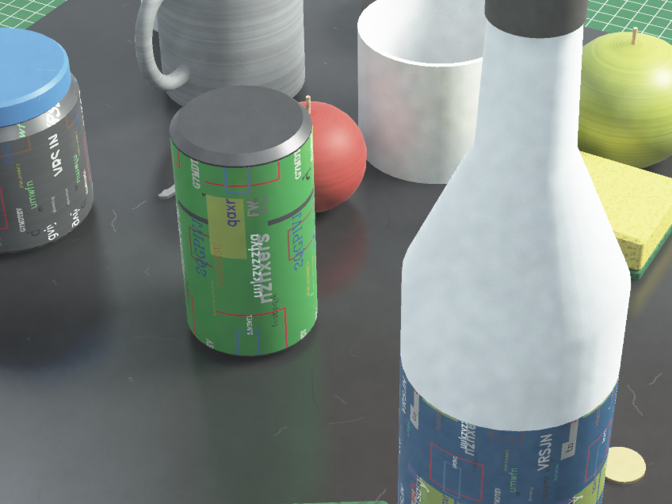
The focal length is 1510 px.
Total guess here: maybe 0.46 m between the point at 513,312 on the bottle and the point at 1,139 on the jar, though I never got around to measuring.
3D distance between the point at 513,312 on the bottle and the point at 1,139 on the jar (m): 0.381
